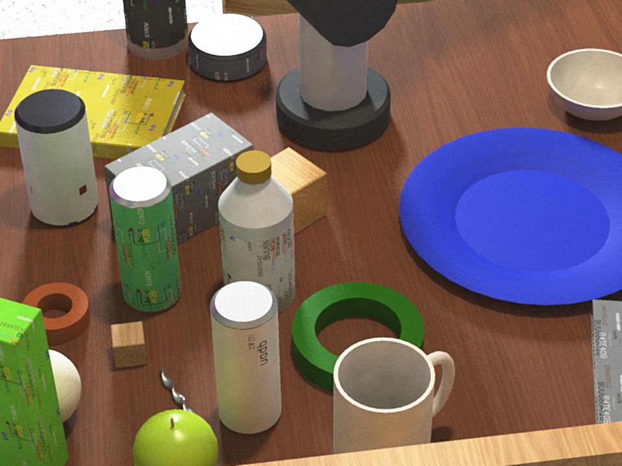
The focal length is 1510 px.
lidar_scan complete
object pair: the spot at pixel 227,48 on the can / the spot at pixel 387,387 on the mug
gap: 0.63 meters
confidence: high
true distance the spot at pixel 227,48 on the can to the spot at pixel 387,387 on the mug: 0.63 meters
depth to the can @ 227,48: 1.93 meters
